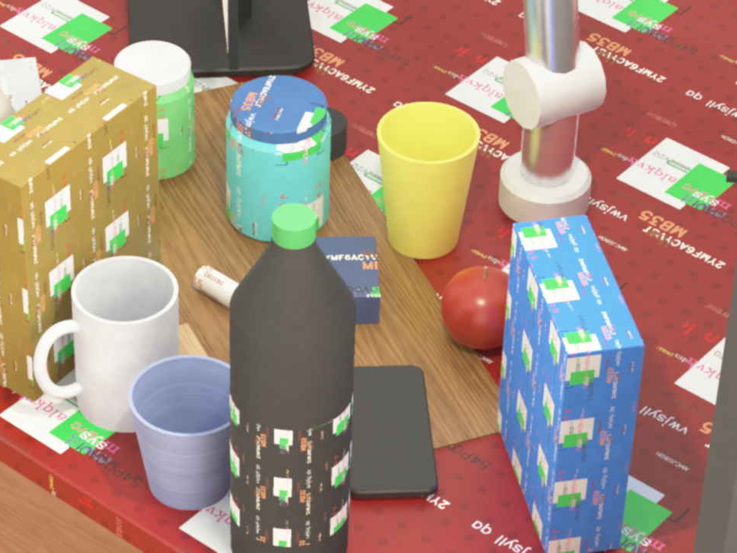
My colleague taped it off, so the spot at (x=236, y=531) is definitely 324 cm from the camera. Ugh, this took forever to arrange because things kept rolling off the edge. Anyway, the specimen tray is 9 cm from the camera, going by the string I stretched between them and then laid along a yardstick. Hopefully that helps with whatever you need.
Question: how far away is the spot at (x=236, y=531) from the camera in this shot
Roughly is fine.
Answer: 324 cm.

